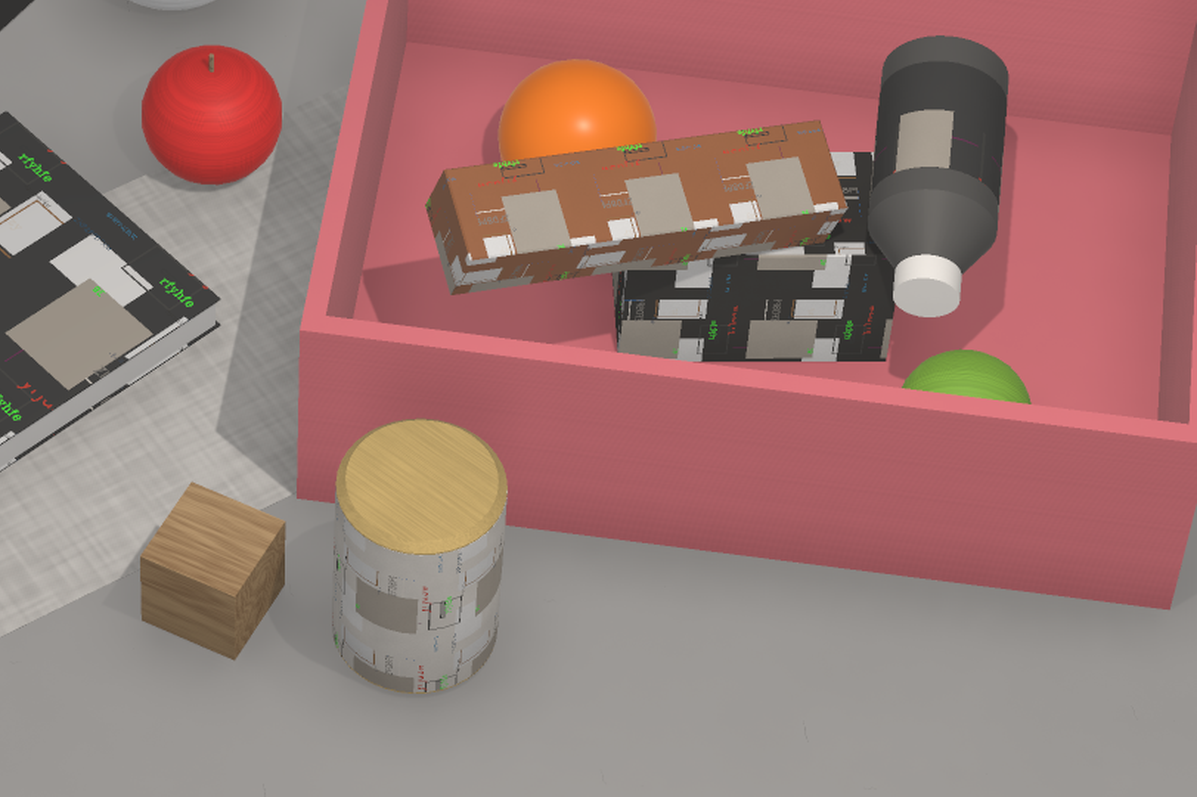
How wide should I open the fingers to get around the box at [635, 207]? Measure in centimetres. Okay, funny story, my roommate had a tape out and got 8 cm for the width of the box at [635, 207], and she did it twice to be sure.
8 cm
